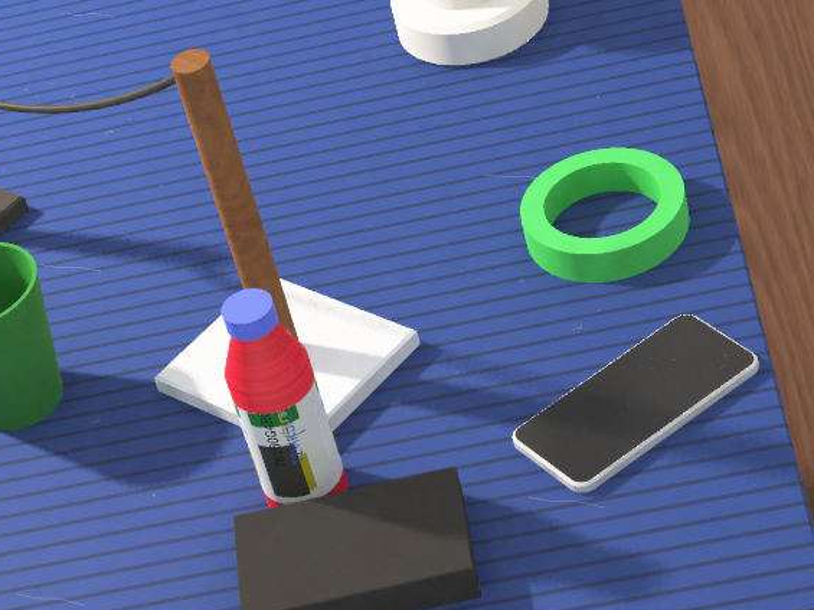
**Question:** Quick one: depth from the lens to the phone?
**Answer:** Roughly 1.53 m

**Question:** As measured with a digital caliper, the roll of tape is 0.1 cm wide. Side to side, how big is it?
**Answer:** That 0.1 cm doesn't fit this picture. I'd estimate 0.1 m.

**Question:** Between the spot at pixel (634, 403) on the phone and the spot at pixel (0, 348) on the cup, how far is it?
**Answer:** Roughly 0.39 m

